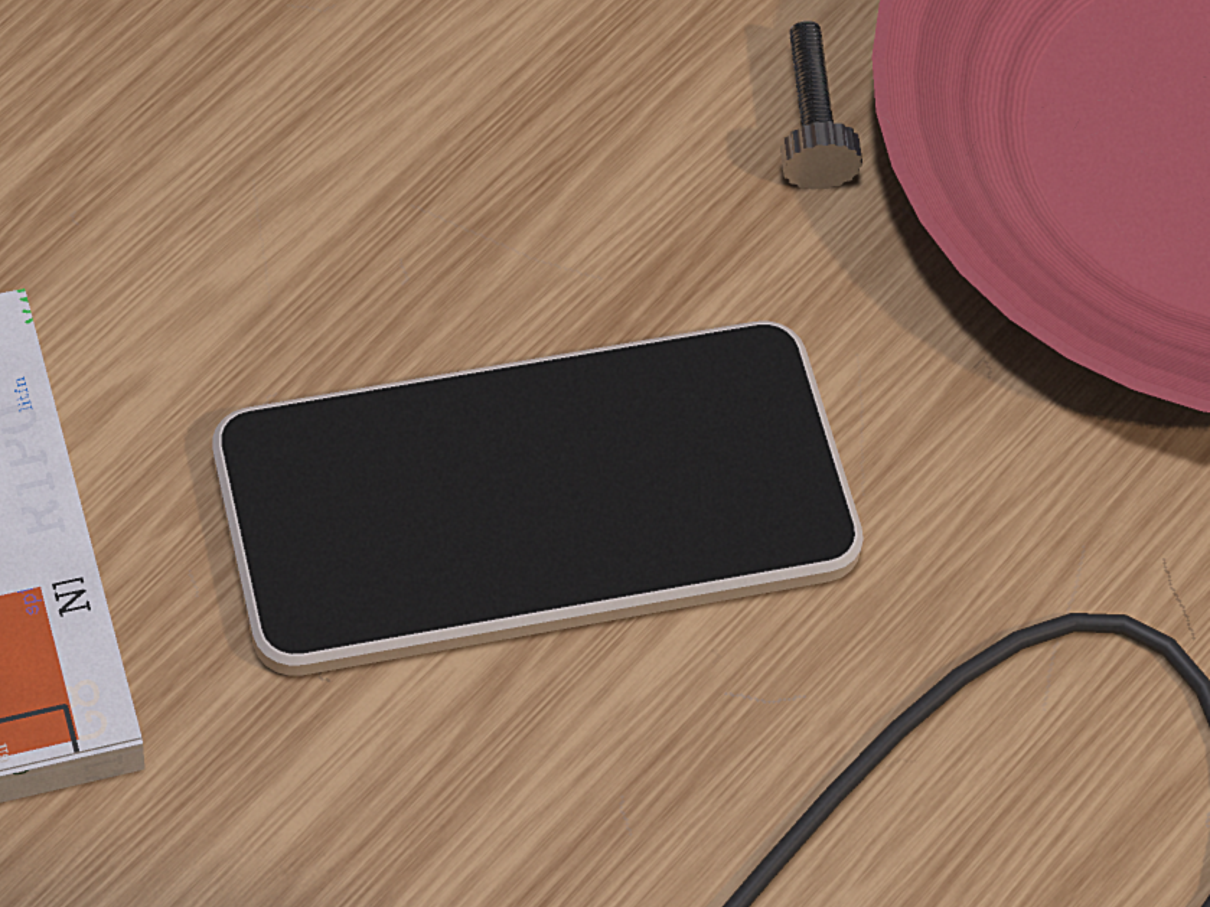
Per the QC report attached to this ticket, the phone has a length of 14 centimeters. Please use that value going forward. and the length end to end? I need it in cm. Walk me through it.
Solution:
Physical span = 14.0 cm (given)
No estimate is needed, so the answer is 14.0 cm.
